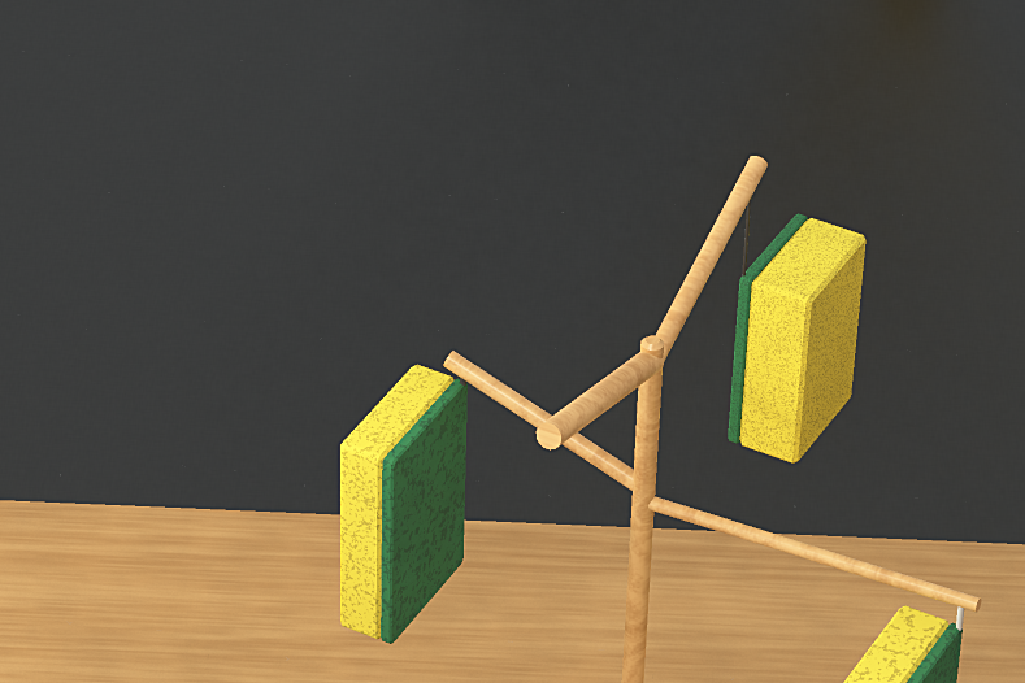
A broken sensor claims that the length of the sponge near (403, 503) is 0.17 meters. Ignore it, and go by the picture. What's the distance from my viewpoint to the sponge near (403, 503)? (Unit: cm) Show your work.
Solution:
Real span ≈ 12.5 cm
Endpoints: (399, 635), (405, 376)
Apparent span = √((405 − 399)² + (635 − 376)²) = 259 px
Focal length ≈ 4760 px
Distance = focal length × real span / apparent span = 4760 × 12.5 / 259 = 229.7 cm
